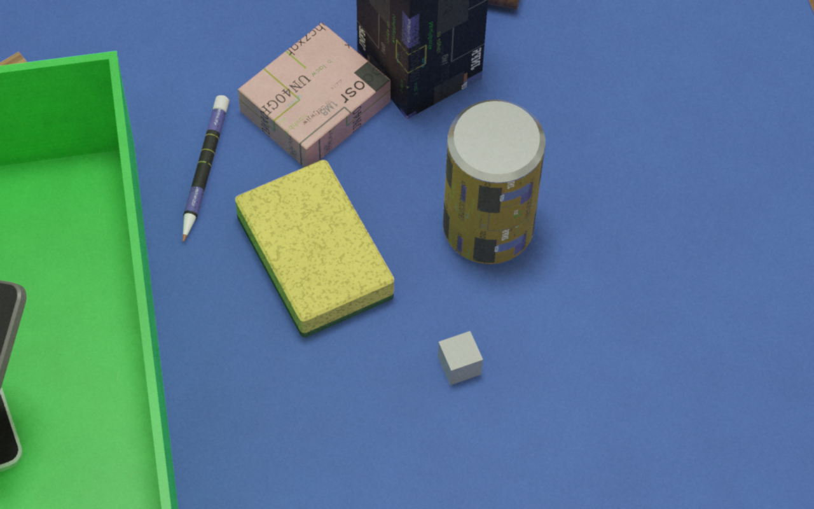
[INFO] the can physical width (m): 0.06
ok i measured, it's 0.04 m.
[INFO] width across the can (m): 0.04
